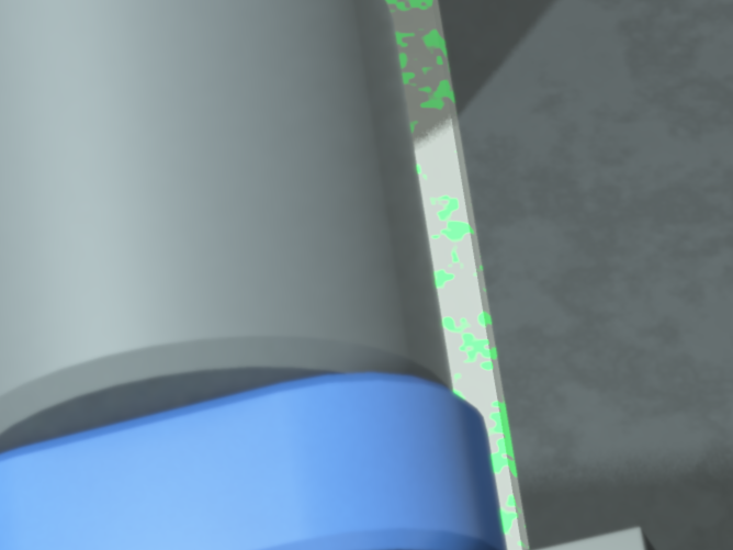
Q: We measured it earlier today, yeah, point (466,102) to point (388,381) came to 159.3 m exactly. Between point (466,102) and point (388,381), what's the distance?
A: Roughly 159.3 centimeters. The 159.3 m figure must have the wrong number or unit.
